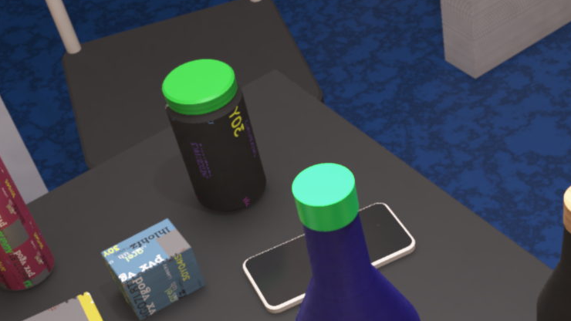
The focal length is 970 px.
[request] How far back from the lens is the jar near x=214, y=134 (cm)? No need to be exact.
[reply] 83
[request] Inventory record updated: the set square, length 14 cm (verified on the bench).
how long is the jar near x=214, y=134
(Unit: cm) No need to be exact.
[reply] 14
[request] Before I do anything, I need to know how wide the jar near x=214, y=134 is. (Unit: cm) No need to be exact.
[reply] 7
